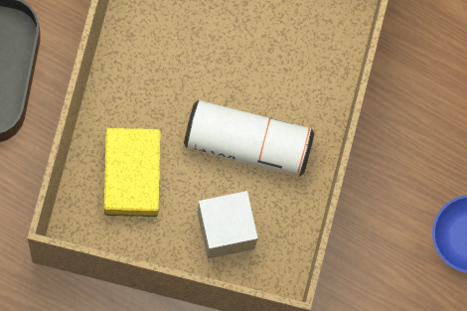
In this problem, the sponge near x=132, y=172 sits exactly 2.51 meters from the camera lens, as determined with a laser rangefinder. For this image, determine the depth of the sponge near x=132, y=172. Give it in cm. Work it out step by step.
Distance: about 251.0 cm (your figure)
There's nothing to calculate: the depth is 251.0 cm.
